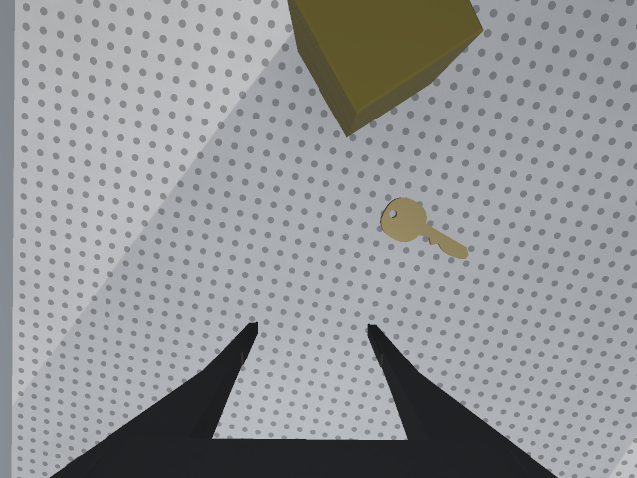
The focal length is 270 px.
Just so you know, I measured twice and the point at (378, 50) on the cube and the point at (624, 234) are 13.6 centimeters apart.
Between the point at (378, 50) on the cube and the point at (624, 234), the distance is 13.6 centimeters.
